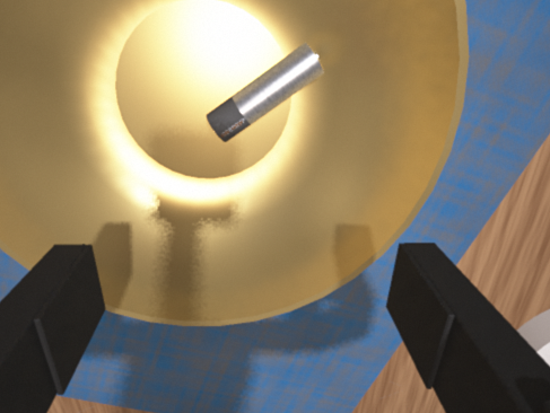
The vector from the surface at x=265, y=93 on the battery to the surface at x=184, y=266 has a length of 8.8 cm.
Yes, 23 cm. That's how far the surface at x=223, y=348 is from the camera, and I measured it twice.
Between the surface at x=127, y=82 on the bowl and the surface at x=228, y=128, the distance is 4.7 cm.
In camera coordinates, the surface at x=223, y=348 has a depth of 23 cm.
